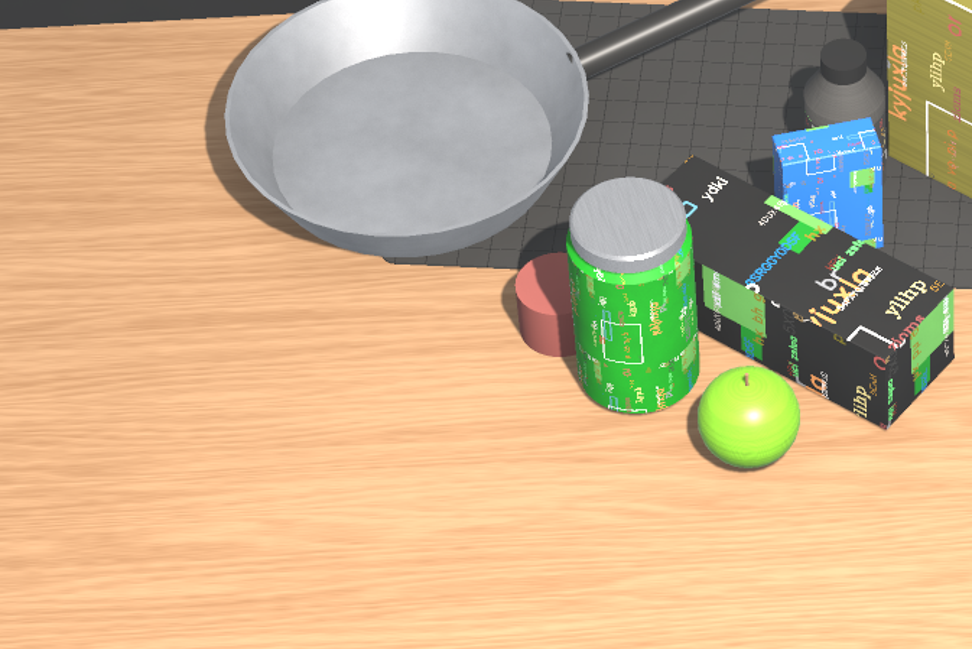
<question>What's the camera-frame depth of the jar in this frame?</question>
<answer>2.96 m</answer>
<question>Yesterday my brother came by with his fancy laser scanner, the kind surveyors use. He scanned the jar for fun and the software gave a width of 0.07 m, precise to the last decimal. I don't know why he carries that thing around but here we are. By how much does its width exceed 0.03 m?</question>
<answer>0.04 m</answer>
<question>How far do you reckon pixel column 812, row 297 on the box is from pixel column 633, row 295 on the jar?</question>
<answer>0.11 m</answer>
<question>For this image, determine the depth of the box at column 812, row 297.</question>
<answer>2.78 m</answer>
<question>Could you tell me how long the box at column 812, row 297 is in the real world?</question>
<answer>0.16 m</answer>
